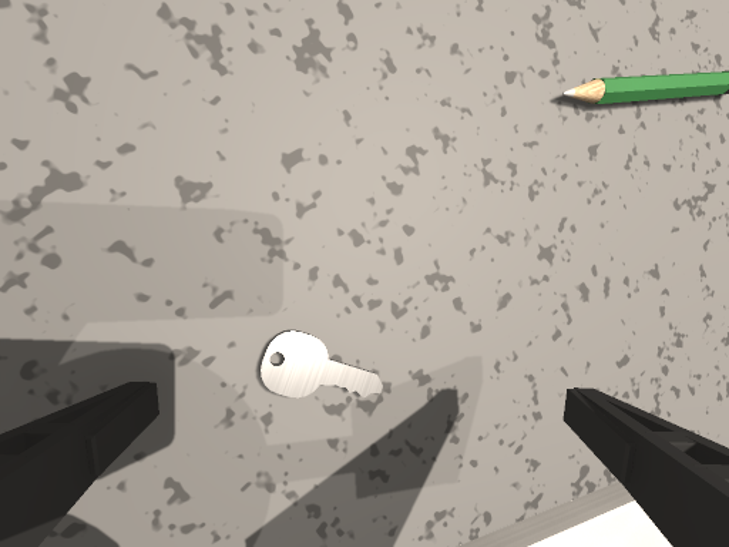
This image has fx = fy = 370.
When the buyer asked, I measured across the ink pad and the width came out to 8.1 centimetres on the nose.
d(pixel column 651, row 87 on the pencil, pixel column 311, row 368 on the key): 16.2 centimetres
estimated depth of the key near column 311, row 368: 10.7 centimetres
